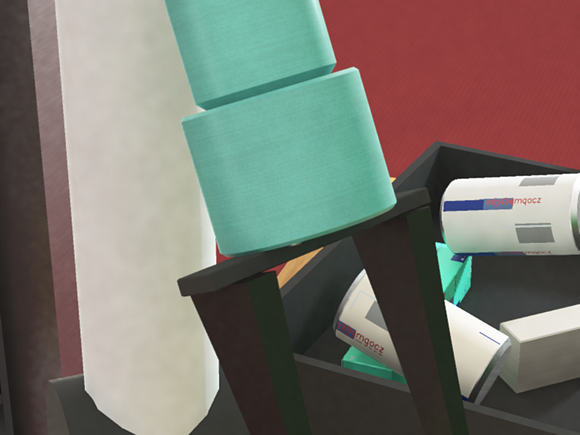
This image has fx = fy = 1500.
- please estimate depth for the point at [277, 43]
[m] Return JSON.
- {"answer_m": 0.478}
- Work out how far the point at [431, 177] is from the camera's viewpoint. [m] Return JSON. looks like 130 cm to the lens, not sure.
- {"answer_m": 1.412}
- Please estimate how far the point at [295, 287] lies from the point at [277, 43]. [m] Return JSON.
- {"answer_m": 0.715}
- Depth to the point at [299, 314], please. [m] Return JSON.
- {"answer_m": 1.202}
